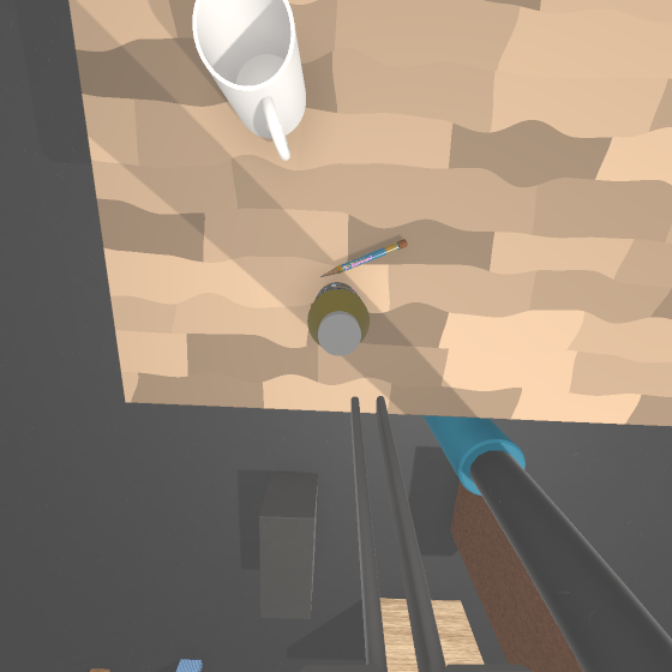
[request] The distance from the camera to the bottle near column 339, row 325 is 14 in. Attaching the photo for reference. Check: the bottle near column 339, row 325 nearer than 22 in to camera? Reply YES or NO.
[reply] YES
